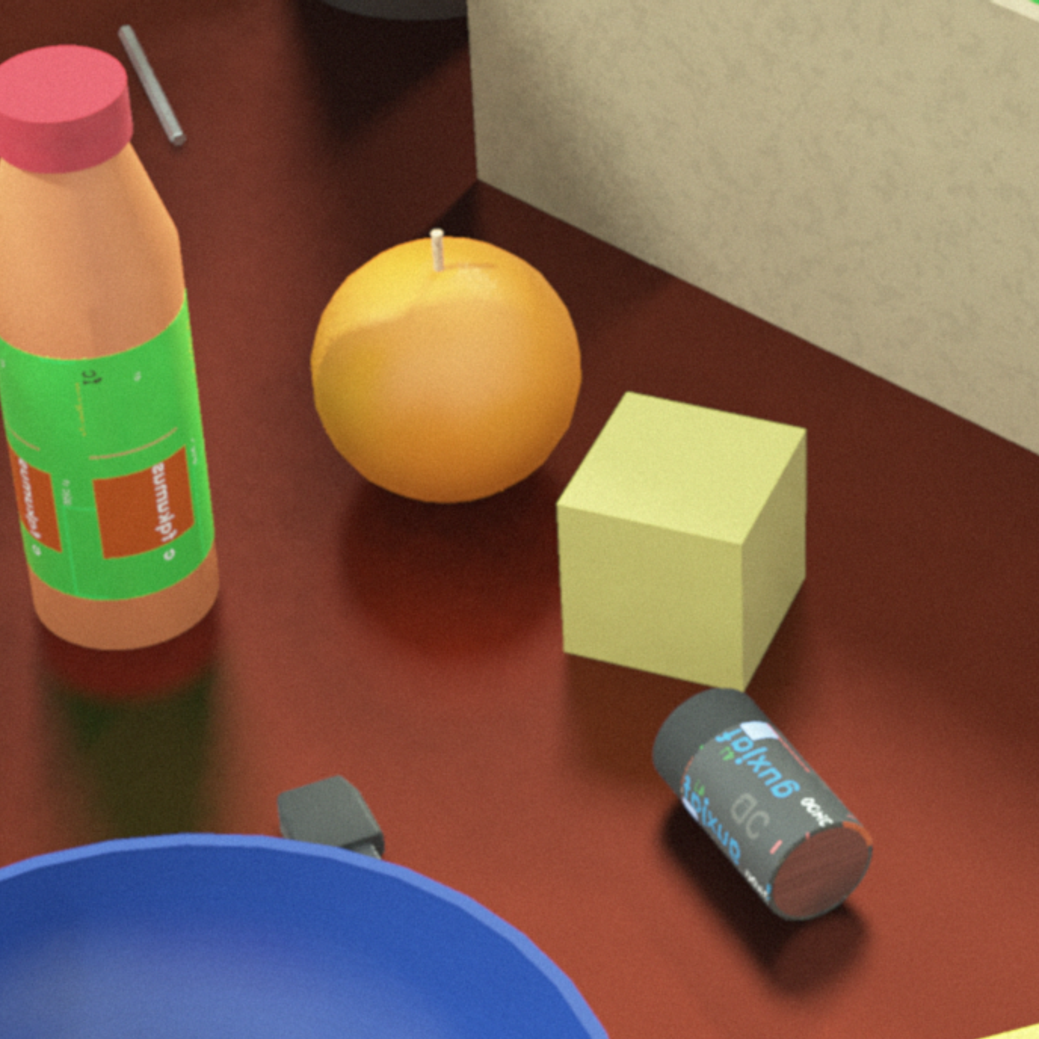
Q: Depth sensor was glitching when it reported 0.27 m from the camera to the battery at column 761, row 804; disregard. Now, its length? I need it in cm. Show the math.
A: Depth ≈ 84.1 cm
Opposite edges: (681, 704), (843, 899)
Apparent span = √((843 - 681)² + (899 - 704)²) = 254 px
Focal length ≈ 3920 px
Physical span = depth · apparent span / focal length = 84.1 · 254 / 3920 = 5.4 cm
